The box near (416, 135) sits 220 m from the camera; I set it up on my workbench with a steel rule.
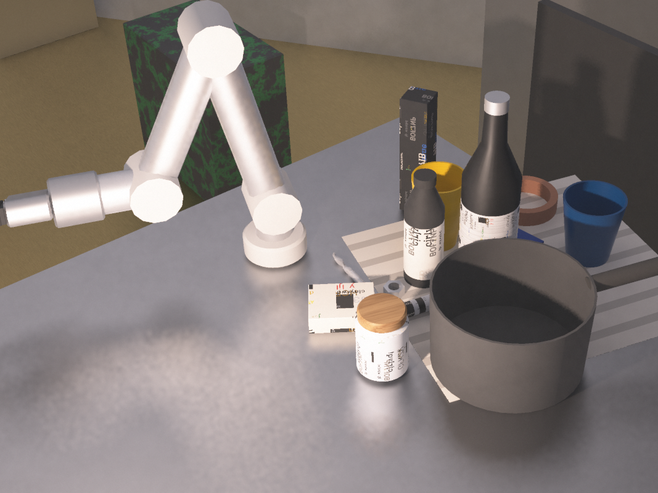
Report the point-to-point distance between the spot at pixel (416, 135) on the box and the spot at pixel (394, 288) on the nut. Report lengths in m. ~0.23 m.
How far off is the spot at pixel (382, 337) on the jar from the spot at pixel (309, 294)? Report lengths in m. ~0.18 m.
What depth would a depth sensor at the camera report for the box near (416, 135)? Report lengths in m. That 220 m doesn't fit this picture. I'd estimate 1.5 m.
